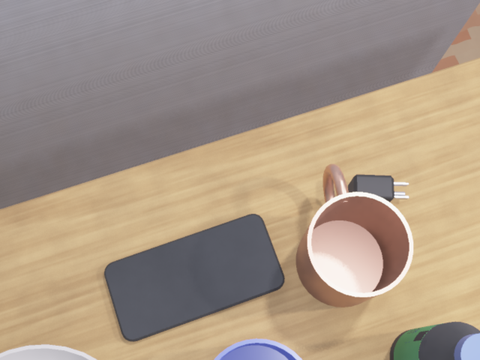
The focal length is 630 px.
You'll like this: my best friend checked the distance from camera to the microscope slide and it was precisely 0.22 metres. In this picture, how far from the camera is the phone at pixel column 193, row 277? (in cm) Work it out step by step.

True size ~ 15.3 cm
Edges: (113, 305), (274, 249)
Size in pixels = sqrt((274 - 113)**2 + (305 - 249)**2) = 170 px
Distance = focal length * true size / size in pixels = 630 * 15.3 / 170 = 56.7 cm
